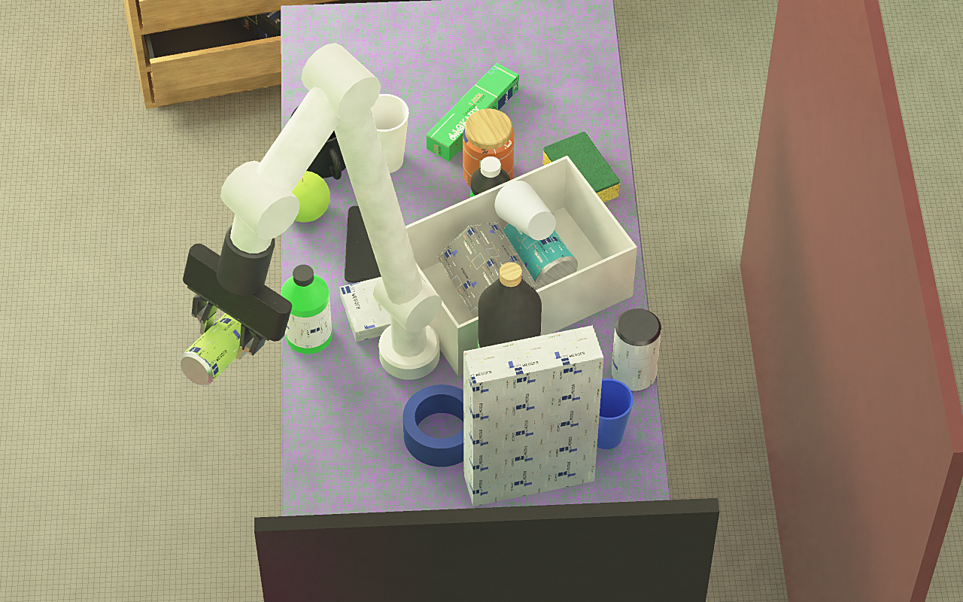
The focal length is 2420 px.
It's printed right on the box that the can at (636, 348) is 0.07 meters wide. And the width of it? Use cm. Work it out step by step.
Physical span = 7.0 cm (as stated)
Answer: 7.0 cm
